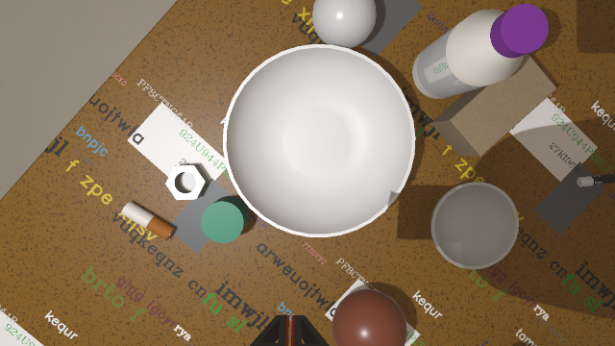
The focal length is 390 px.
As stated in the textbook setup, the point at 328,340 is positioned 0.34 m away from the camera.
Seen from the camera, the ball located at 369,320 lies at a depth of 0.28 m.
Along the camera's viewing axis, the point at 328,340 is 0.34 m out.
